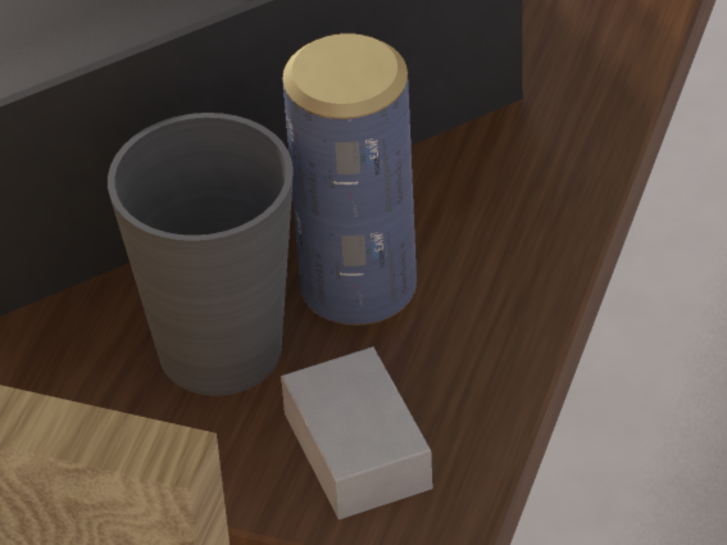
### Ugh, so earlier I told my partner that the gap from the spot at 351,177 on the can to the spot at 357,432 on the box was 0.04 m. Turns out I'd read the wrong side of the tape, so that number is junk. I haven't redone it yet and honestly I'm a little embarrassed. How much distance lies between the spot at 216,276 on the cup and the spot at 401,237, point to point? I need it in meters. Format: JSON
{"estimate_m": 0.1}

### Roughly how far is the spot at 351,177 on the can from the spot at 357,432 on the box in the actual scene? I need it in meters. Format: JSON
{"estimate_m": 0.11}

